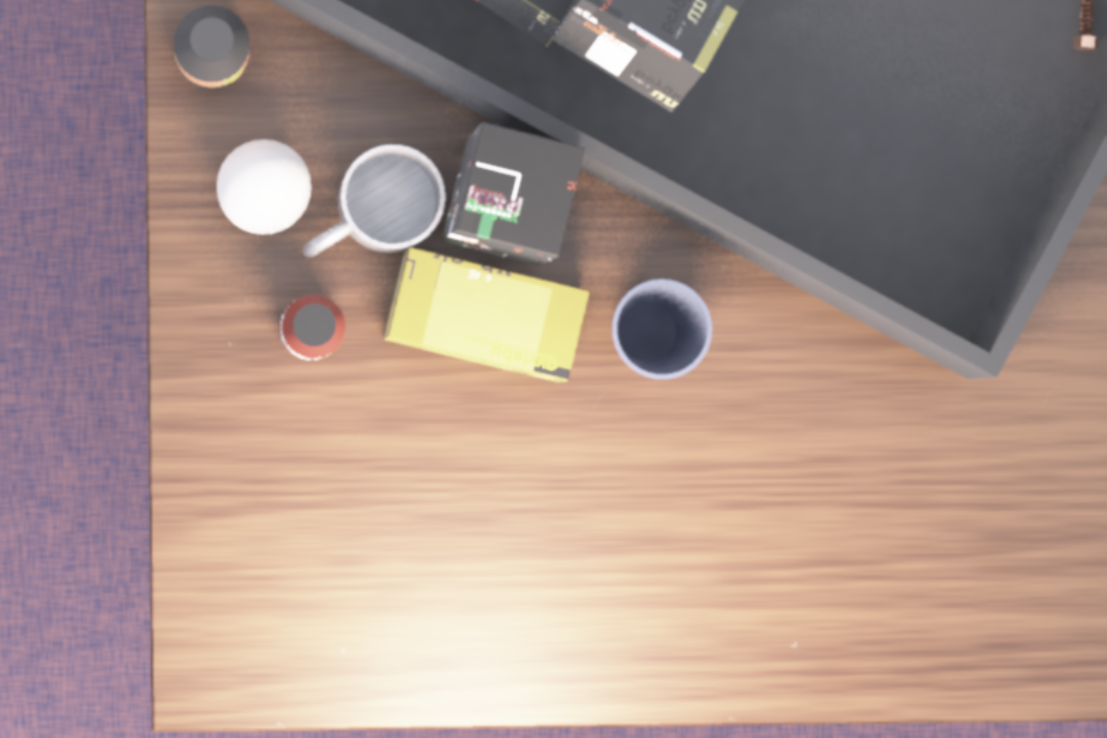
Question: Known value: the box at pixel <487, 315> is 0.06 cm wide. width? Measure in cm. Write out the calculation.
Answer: 0.06 cm can't be right, so I'll go by the picture.
Depth ~ 306.7 cm
Opposite edges: (475, 360), (497, 269)
Size in pixels = sqrt((497 - 475)**2 + (360 - 269)**2) = 94 px
Focal length ~ 4400 px
True size = depth * size in pixels / focal length = 306.7 * 94 / 4400 = 6.6 cm
